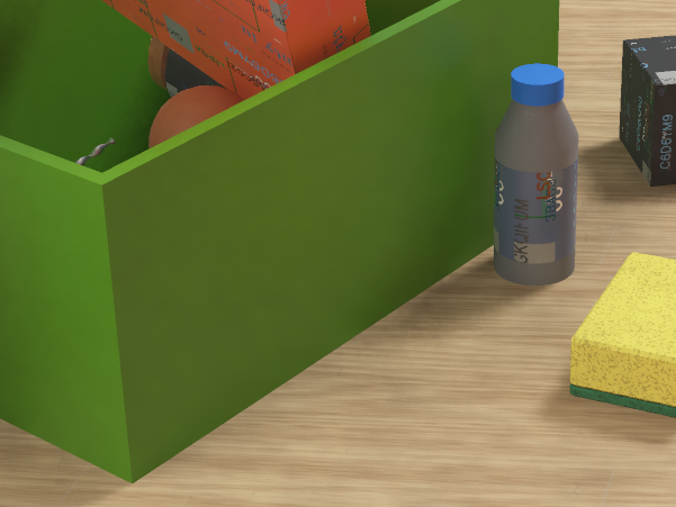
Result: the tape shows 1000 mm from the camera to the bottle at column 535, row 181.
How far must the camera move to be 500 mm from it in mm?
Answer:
500 mm.
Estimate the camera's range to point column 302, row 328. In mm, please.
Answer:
953 mm.
